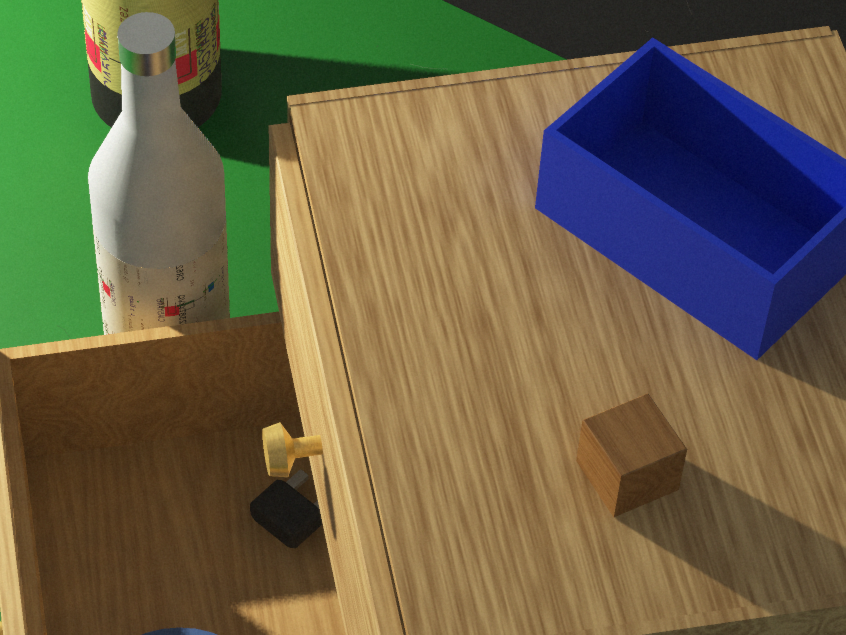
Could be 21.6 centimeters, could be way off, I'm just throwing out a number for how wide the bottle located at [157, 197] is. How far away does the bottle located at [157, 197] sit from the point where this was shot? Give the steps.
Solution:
Real size ≈ 7.5 cm
Edge pixels: (88, 177), (222, 163)
Size in the image = sqrt((222 - 88)^2 + (177 - 163)^2) = 135 px
Focal length ≈ 2550 px
Depth = focal length * real size / size in the image = 2550 * 7.5 / 135 = 141.7 cm
